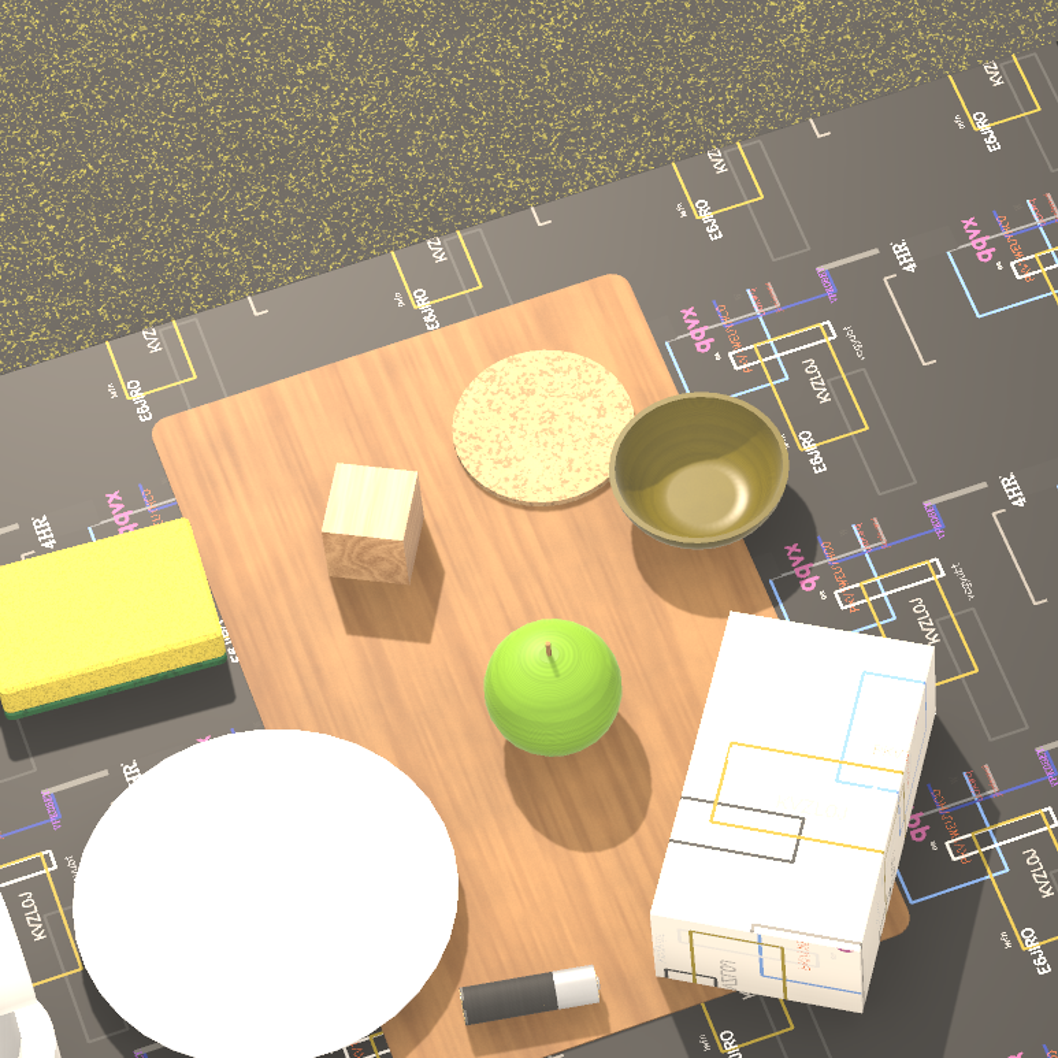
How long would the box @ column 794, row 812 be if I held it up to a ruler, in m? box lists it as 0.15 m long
That's given as 0.15 m.
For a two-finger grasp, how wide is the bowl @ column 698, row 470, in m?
0.07 m wide.
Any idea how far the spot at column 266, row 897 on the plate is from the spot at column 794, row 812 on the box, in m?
I get 0.22 m.
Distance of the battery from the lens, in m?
That's 2.58 m.
